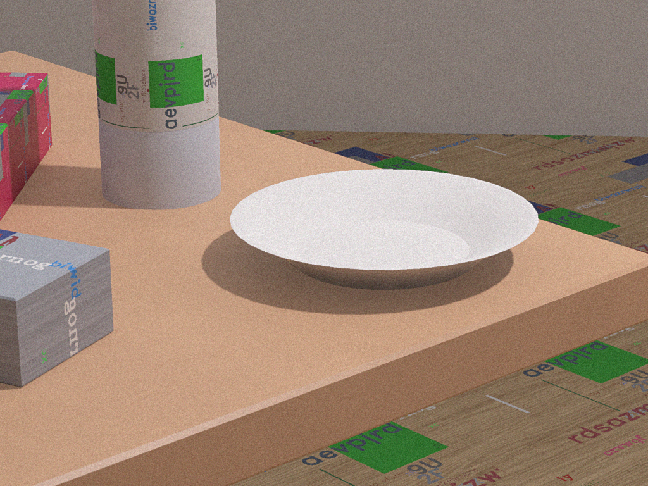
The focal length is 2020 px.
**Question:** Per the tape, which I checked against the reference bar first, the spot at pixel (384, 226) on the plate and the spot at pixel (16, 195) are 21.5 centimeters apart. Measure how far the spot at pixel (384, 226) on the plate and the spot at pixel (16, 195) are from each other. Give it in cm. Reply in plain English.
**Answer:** It comes to 21.5 centimeters.

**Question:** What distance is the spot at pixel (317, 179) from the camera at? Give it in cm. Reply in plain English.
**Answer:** Depth: 109.1 centimeters.

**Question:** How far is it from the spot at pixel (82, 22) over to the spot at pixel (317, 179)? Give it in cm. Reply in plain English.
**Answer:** Straight line: 317.9 centimeters.

